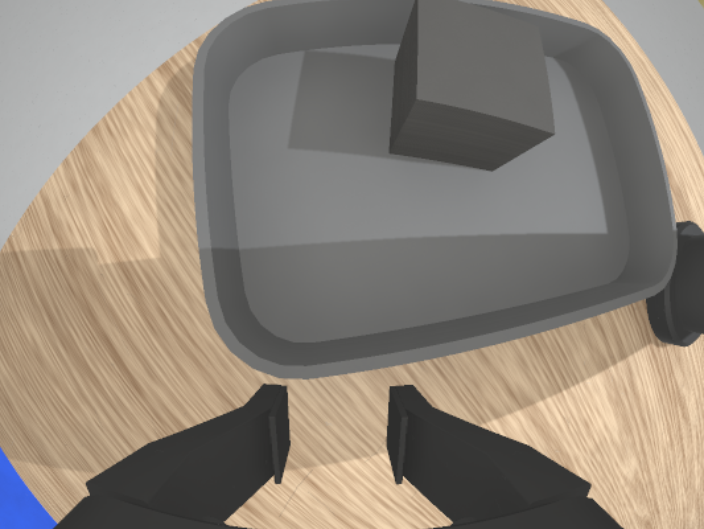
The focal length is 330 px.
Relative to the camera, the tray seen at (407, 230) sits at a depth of 147mm.
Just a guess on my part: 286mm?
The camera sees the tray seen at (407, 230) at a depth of 147mm.
